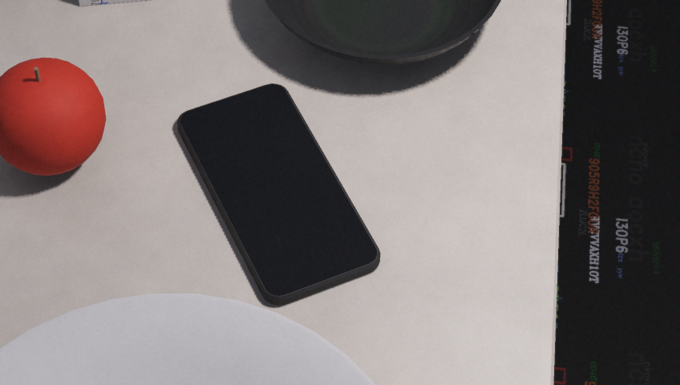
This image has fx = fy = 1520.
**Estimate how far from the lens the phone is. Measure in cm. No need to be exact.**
89 cm

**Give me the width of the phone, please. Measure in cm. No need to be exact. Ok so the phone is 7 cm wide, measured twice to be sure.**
7 cm

